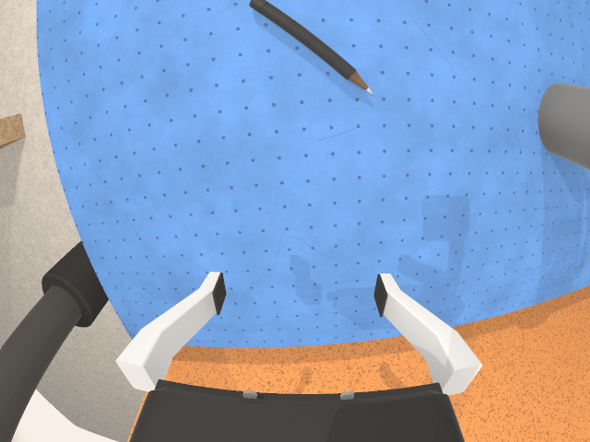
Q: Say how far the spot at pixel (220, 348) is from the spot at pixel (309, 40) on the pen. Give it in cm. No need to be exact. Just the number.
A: 43
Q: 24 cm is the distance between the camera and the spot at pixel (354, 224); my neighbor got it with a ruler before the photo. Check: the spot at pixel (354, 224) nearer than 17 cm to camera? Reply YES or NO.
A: NO
